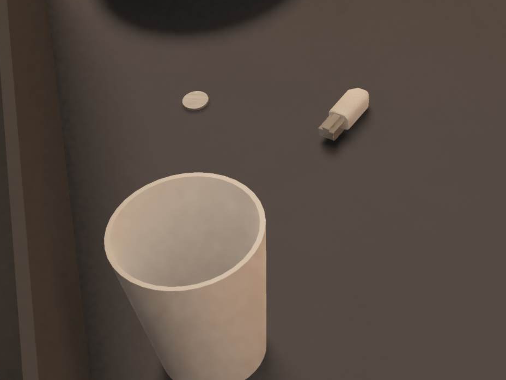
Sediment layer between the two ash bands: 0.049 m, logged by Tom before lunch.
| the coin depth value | 1.083 m |
